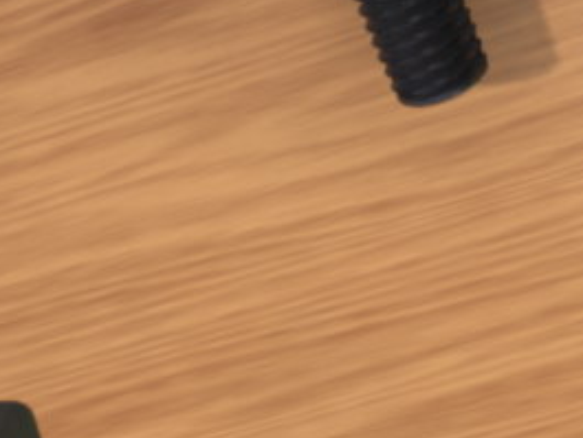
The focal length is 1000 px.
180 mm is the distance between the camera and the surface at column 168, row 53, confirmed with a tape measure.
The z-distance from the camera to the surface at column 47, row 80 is 186 mm.
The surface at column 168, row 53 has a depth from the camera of 180 mm.
